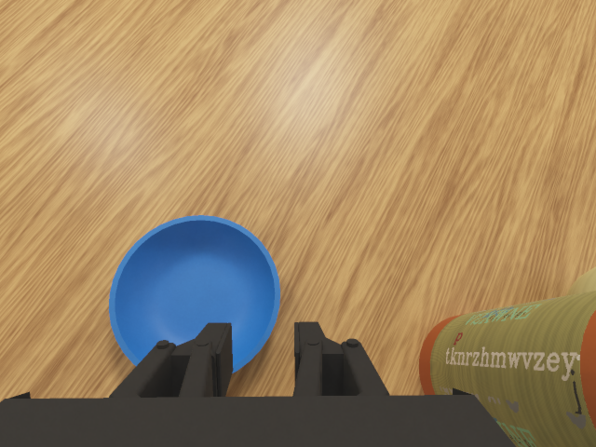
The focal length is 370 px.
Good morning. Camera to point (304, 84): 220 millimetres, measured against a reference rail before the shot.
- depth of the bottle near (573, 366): 90 millimetres
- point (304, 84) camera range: 220 millimetres
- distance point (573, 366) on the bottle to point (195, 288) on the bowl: 141 millimetres
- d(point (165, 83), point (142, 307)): 127 millimetres
